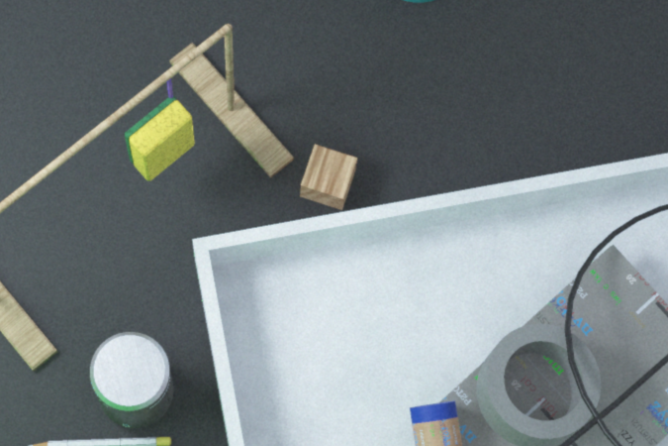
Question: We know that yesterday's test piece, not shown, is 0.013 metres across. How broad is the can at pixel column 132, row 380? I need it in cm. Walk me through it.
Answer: Depth ≈ 197.4 cm
Edge pixels: (96, 394), (168, 365)
Apparent size = √((168 - 96)² + (394 - 365)²) = 78 px
Focal length ≈ 2130 px
Real size = depth · apparent size / focal length = 197.4 · 78 / 2130 = 7.2 cm
